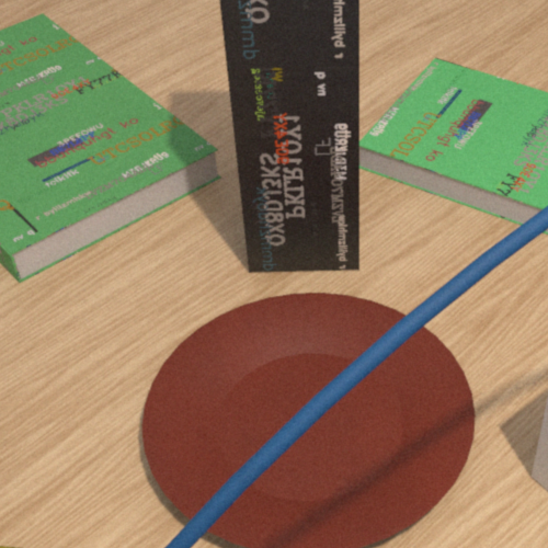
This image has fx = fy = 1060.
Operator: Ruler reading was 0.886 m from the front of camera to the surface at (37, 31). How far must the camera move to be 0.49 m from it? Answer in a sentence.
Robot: That comes to 0.396 m.
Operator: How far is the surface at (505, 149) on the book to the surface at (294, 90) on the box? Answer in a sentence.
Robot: It comes to 0.215 m.
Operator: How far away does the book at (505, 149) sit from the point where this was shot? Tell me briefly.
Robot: 0.757 m.
